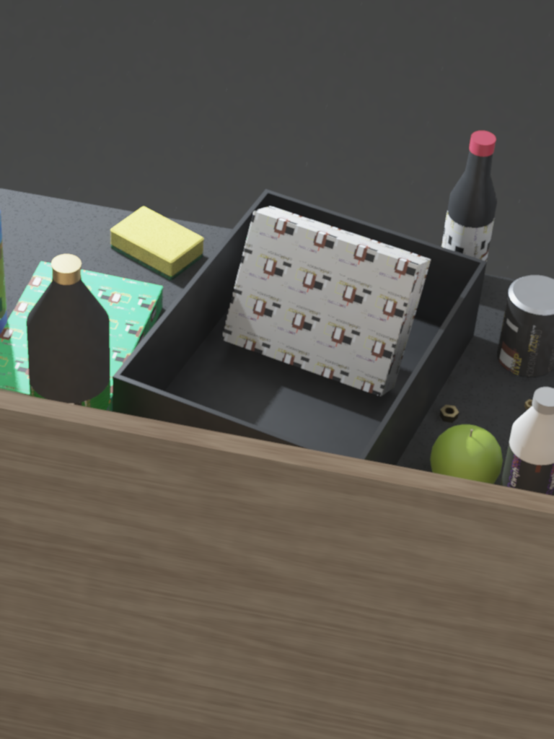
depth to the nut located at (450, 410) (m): 2.1
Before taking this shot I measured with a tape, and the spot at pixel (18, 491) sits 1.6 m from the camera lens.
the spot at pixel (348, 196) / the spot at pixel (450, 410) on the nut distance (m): 1.9
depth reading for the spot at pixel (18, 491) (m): 1.6
